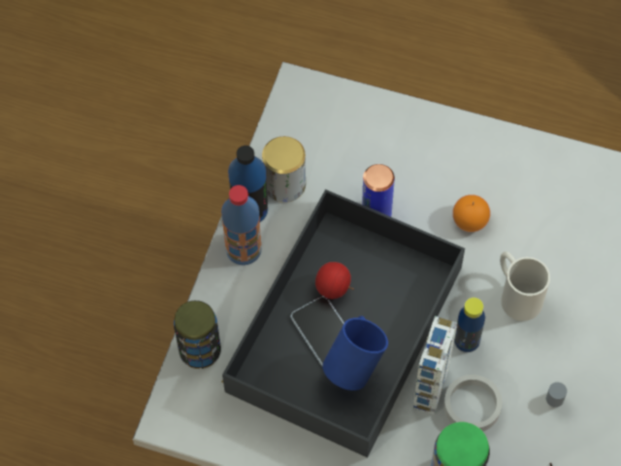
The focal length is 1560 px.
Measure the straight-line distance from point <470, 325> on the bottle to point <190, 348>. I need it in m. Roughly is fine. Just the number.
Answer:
0.5
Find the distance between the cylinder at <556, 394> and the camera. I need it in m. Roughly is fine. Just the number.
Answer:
2.5
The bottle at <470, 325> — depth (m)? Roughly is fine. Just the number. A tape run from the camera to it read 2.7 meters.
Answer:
2.7
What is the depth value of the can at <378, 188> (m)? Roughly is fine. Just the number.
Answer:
2.8
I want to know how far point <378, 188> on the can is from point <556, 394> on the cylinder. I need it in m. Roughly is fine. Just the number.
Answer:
0.5
